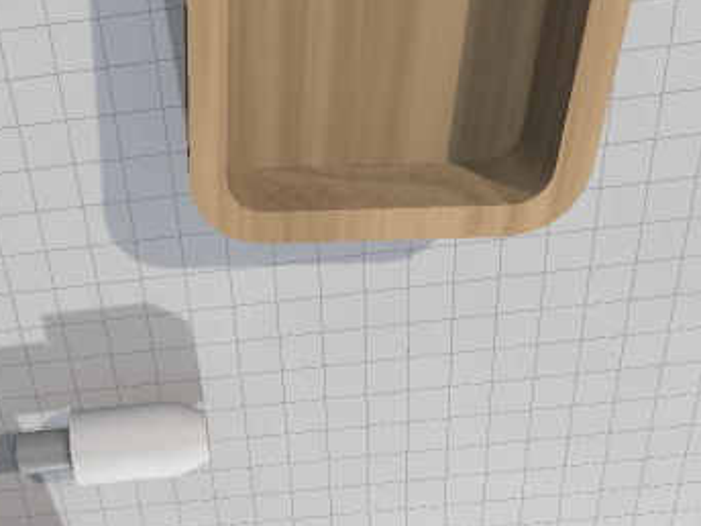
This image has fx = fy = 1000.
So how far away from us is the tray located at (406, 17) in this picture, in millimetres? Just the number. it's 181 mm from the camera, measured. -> 181
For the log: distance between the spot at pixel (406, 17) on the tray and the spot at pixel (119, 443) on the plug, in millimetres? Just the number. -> 102
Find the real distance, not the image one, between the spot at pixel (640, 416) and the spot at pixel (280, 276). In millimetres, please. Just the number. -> 92
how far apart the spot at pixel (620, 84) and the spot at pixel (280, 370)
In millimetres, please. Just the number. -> 87
